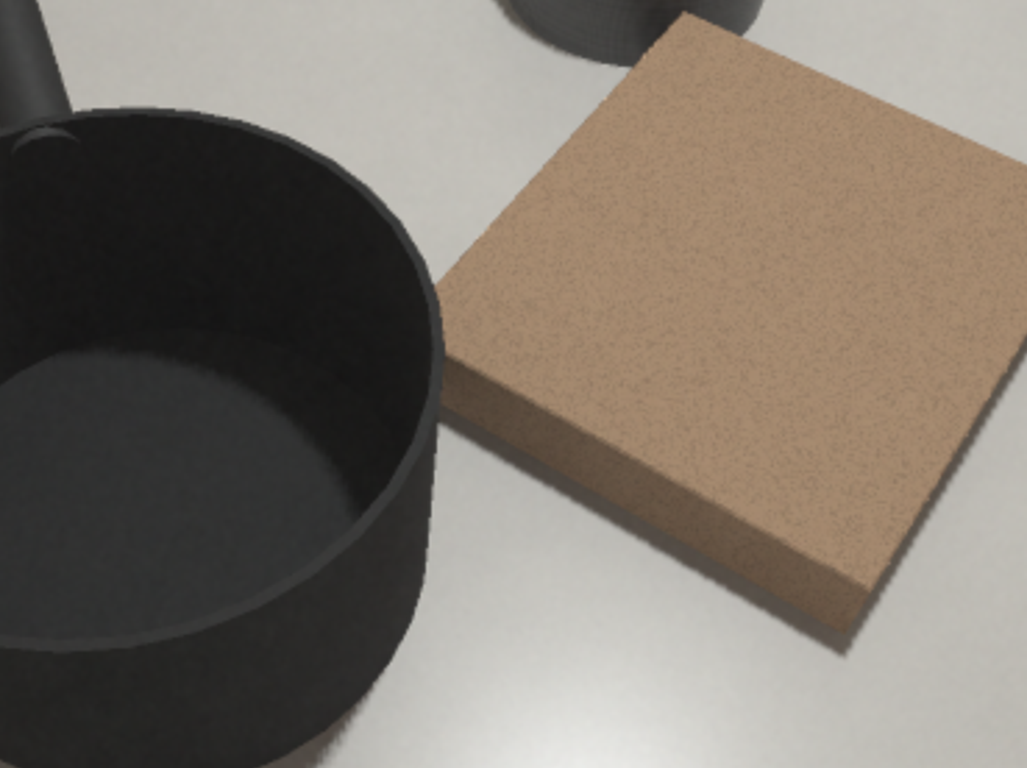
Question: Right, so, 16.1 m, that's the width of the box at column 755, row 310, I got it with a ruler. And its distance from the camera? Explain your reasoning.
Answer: 16.1 m can't be right, so I'll go by the picture.
Real size ~ 16.1 cm
Opposite edges: (542, 170), (975, 417)
Apparent size = sqrt((975 - 542)**2 + (417 - 170)**2) = 498 px
Focal length ~ 1400 px
Distance from the camera = focal length * real size / apparent size = 1400 * 16.1 / 498 = 45.3 cm
